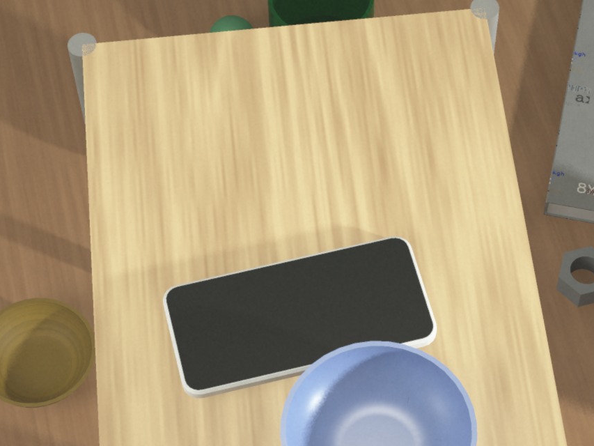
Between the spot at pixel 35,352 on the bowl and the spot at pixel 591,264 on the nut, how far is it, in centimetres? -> 43.6 cm.
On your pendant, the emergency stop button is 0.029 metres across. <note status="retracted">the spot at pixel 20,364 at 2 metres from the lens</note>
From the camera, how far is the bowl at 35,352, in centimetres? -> 137.3 cm.
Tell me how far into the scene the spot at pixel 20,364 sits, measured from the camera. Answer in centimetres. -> 136.9 cm.
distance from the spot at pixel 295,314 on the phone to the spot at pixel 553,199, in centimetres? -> 43.9 cm.
